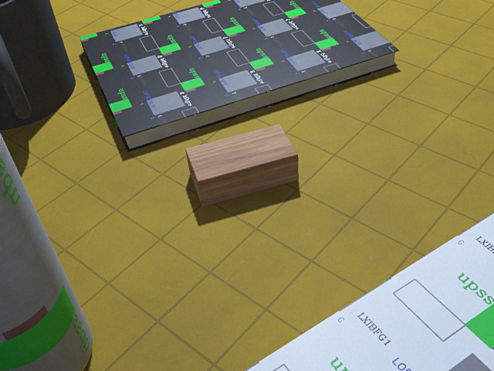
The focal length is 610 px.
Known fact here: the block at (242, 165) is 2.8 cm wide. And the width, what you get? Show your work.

Actual size ≈ 2.8 cm (from the question)
Answer: 2.8 cm
